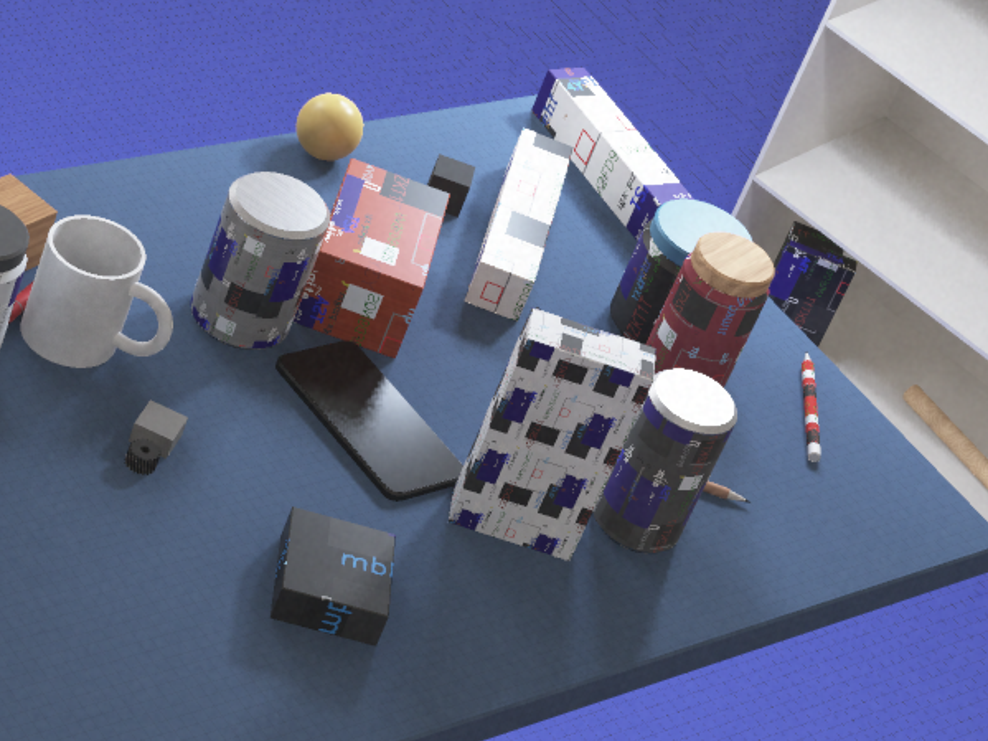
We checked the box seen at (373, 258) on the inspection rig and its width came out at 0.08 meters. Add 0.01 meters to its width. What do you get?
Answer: 0.09 meters
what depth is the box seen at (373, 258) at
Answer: 2.3 meters
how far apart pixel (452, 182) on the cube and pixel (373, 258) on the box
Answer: 0.2 meters
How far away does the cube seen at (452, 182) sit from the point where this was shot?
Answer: 2.49 meters
